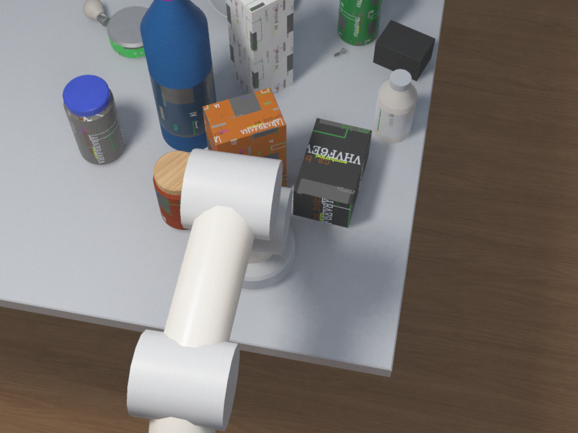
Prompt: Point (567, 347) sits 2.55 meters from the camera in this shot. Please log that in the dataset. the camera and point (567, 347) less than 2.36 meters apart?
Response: No

